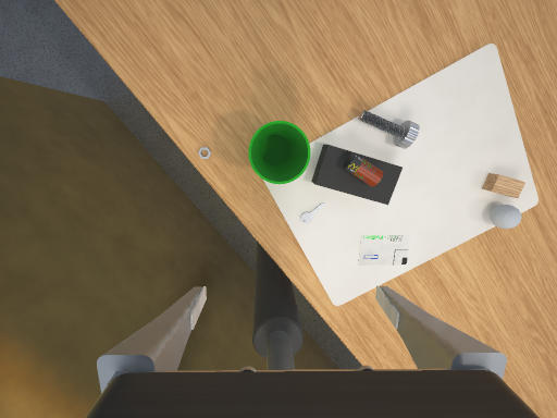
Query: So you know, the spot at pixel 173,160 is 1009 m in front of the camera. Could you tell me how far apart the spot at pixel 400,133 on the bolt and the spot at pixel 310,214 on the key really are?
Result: I get 178 millimetres.
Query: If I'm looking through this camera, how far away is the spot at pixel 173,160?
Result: I think there's been a mix-up: it looks like 1009 millimetres, not 1009 m.
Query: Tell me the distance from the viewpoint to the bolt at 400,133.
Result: Roughly 391 millimetres.
